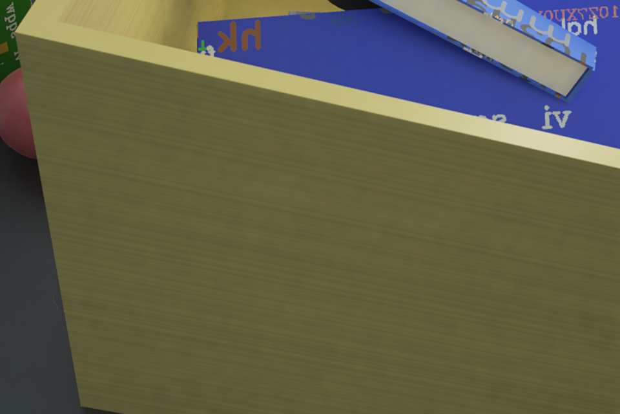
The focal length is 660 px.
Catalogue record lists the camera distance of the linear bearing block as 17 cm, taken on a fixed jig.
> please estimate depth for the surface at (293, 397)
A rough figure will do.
28 cm
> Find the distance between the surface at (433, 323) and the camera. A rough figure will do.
23 cm
